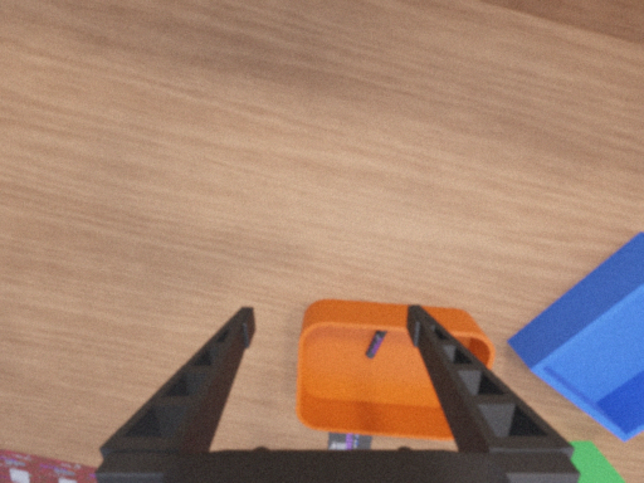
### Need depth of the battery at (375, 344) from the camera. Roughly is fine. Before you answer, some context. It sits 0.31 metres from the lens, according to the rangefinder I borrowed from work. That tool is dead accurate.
0.31 metres

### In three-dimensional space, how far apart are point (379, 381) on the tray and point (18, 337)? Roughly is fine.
roughly 0.41 metres

